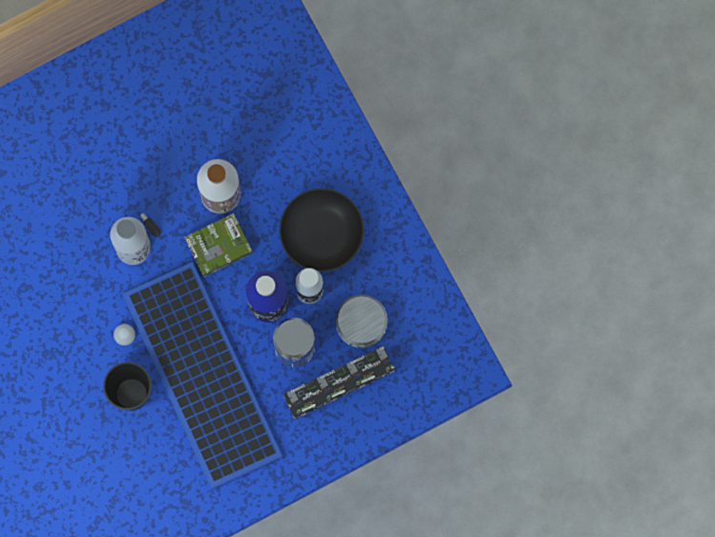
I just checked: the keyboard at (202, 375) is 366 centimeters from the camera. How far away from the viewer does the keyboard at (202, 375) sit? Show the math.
Depth = 366.0 cm (as stated)
Answer: 366.0 cm
